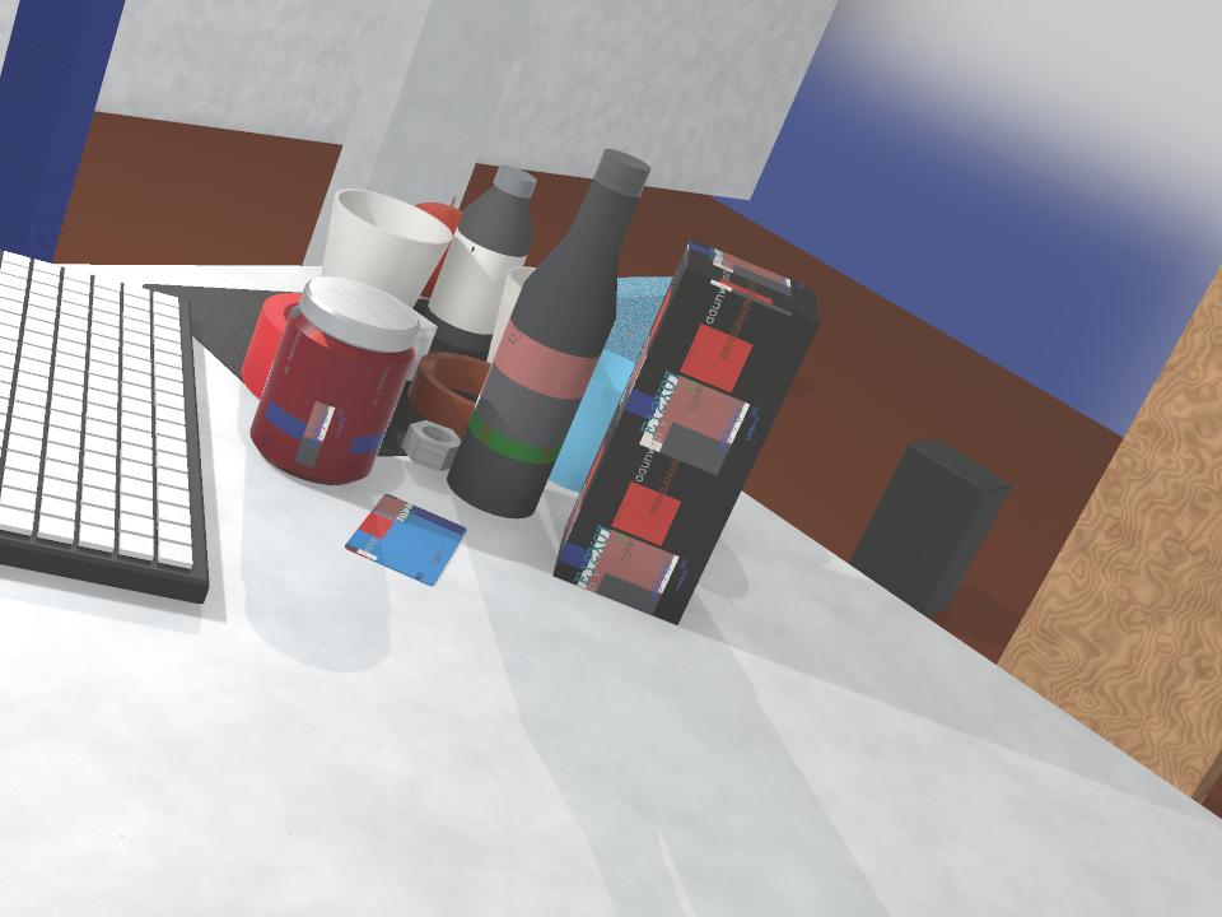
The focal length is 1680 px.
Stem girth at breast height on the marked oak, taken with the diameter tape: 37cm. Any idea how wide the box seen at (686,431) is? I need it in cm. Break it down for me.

Depth ≈ 95.7 cm
Endpoints: (619, 405), (753, 463)
Apparent span = √((753 − 619)² + (463 − 405)²) = 146 px
Actual span = depth × apparent span / focal length = 95.7 × 146 / 1680 = 8.3 cm
